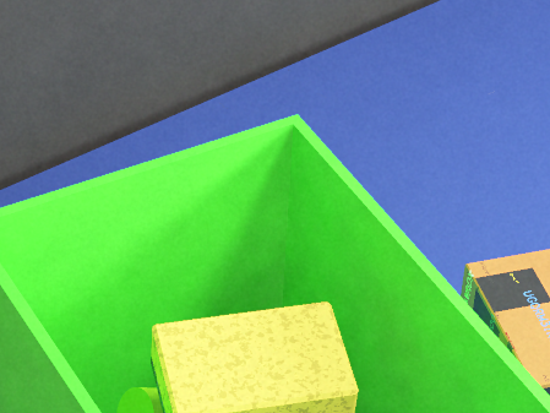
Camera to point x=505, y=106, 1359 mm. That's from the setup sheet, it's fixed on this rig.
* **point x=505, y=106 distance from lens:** 1359 mm
